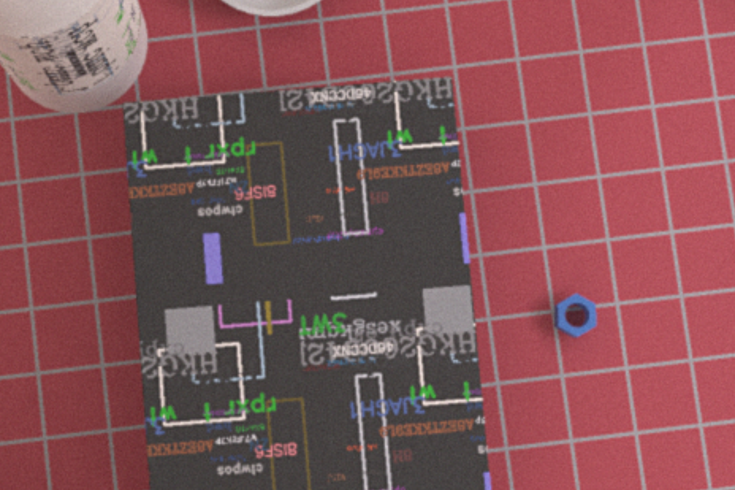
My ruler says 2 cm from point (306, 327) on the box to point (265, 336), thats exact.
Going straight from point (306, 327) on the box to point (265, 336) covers 2 cm.
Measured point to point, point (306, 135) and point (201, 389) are 13.1 cm apart.
